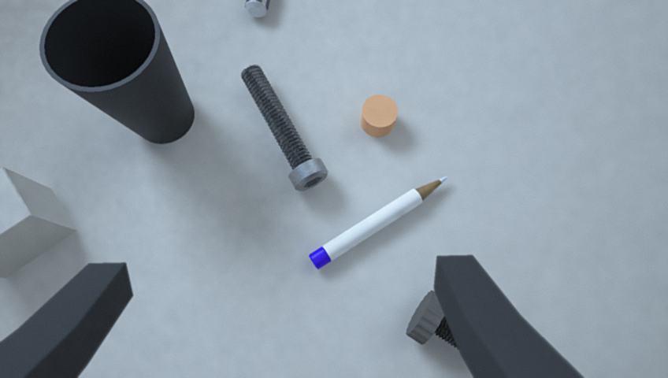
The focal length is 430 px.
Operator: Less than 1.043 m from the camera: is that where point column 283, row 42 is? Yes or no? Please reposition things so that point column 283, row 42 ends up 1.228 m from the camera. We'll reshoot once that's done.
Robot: Yes.
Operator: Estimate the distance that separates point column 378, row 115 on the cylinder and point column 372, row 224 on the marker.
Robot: 0.093 m.
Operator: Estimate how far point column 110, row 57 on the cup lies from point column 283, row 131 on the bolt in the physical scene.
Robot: 0.144 m.
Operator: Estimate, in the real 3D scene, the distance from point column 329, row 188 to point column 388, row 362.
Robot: 0.146 m.
